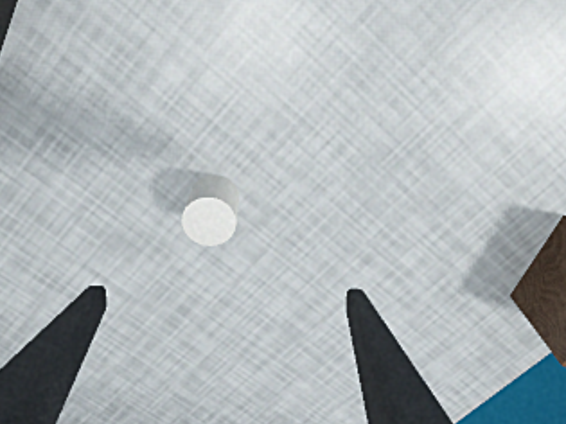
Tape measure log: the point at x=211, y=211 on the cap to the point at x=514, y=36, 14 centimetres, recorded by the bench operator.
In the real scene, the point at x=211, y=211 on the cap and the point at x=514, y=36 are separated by 14 centimetres, point to point.
